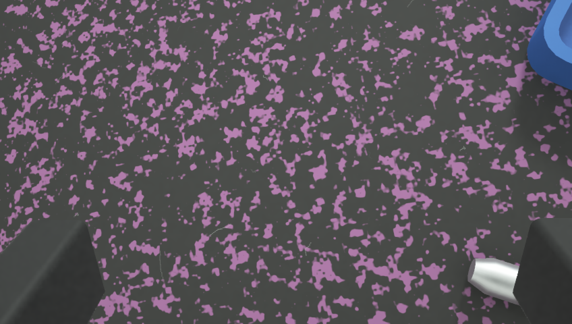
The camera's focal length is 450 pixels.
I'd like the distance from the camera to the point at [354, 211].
About 0.206 metres.

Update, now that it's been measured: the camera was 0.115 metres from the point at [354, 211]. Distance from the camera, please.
0.115 metres.

